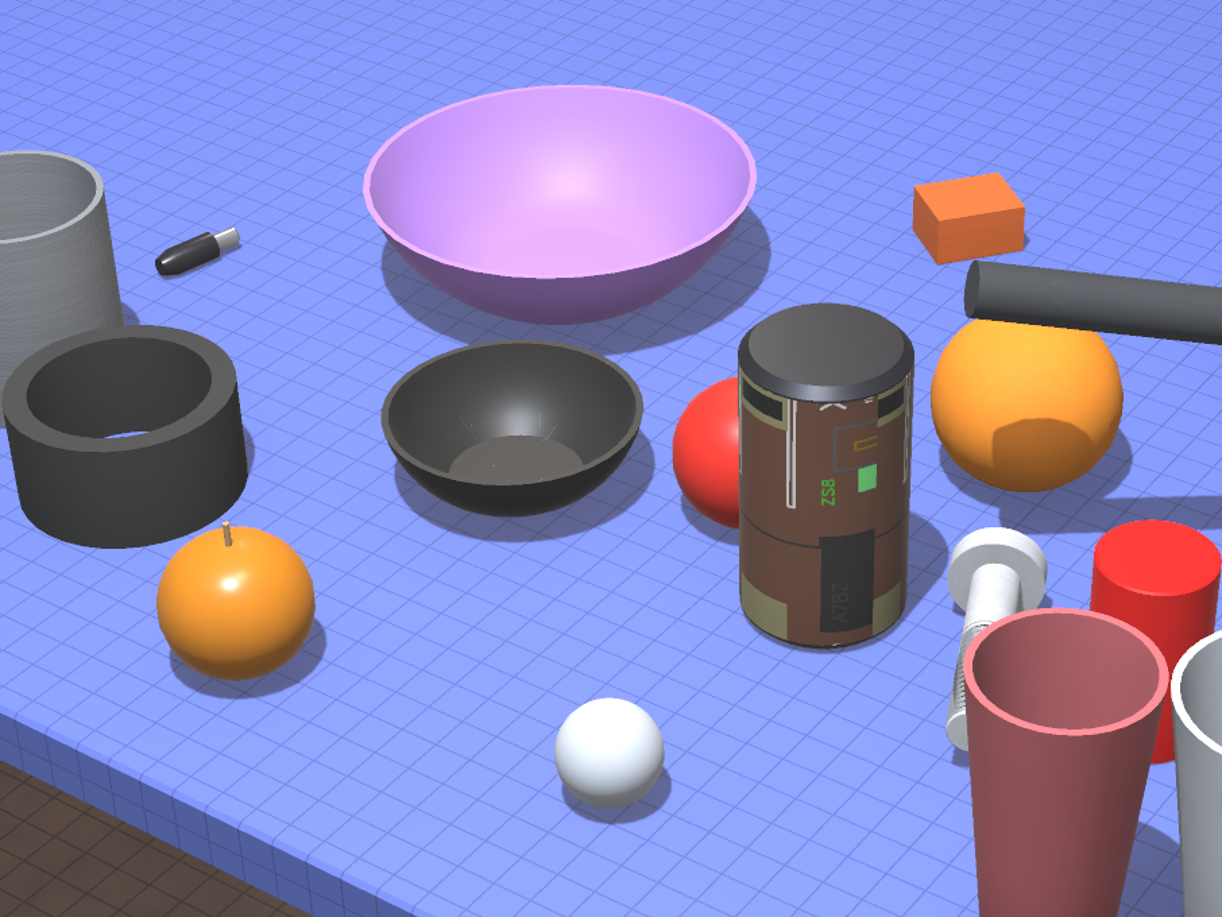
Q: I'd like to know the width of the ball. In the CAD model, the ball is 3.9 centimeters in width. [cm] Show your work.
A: True size ≈ 3.9 cm (given)
There's nothing to calculate: the width is 3.9 cm.
